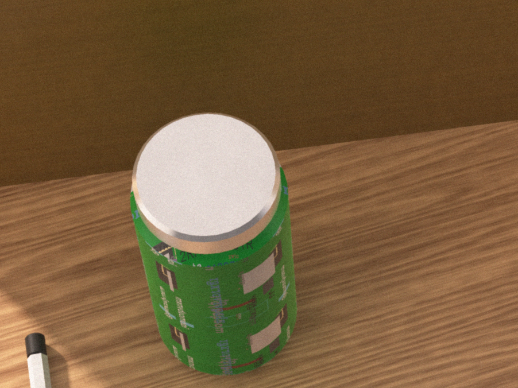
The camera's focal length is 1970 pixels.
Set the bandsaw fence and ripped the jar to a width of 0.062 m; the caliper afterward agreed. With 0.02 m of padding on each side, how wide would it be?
0.102 m
